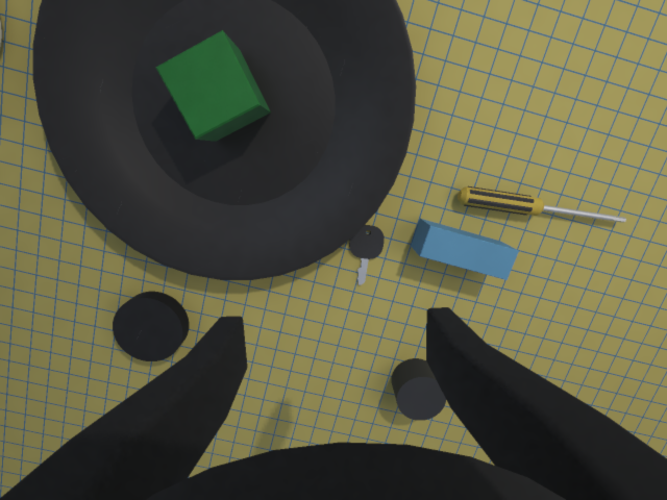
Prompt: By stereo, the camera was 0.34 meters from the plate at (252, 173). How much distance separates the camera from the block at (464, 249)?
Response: Depth: 0.325 meters.

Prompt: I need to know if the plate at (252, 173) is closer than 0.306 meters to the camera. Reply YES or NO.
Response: NO

